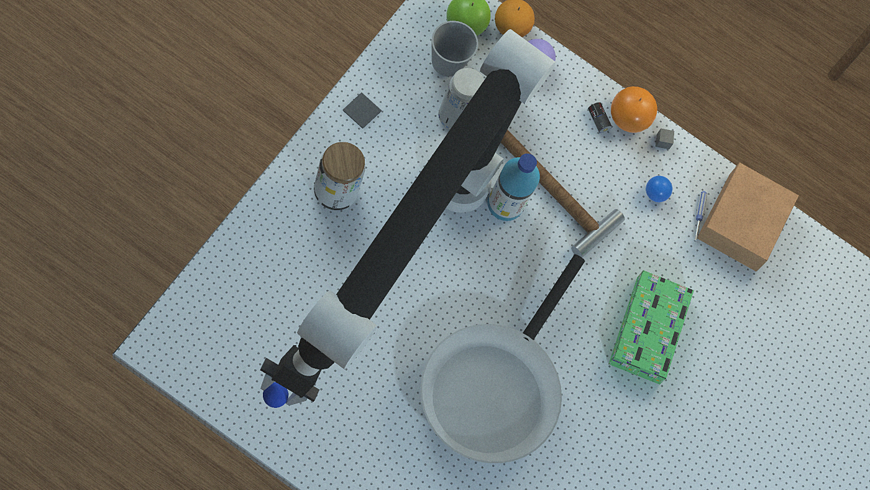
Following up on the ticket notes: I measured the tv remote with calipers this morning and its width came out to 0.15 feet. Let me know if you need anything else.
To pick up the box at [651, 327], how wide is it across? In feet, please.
Approximately 0.3 feet.

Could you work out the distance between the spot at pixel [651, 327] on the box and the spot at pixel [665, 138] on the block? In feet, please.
Somewhere around 1.2 feet.

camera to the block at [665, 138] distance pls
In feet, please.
Its depth is about 9.8 feet.

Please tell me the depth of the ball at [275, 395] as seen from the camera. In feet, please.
That's 8.3 feet.

